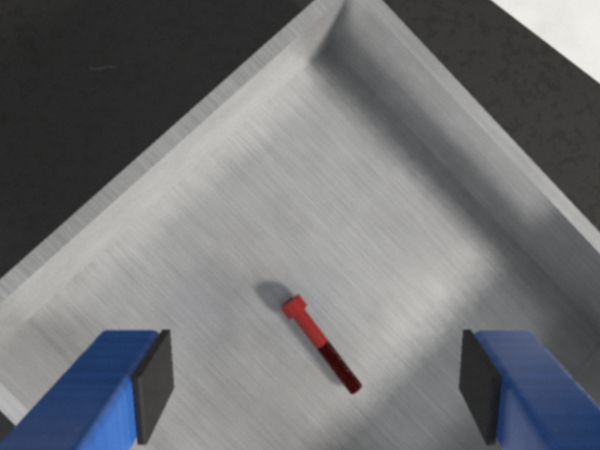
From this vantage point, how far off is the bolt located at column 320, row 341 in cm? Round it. 25 cm.
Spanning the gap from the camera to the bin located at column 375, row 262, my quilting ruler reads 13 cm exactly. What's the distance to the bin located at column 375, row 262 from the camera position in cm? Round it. 13 cm.
